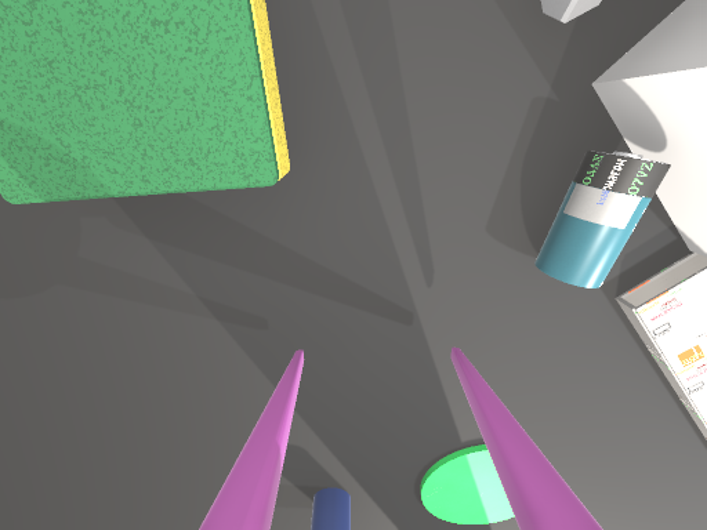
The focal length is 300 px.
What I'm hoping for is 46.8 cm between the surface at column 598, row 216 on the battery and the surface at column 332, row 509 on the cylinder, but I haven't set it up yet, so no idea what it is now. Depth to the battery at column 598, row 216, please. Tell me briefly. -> Estimated at 11.4 cm.
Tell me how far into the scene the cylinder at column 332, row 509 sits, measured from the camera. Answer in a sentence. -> The depth is 21.2 cm.
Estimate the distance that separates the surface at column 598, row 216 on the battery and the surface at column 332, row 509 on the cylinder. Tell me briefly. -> approx 23.9 cm
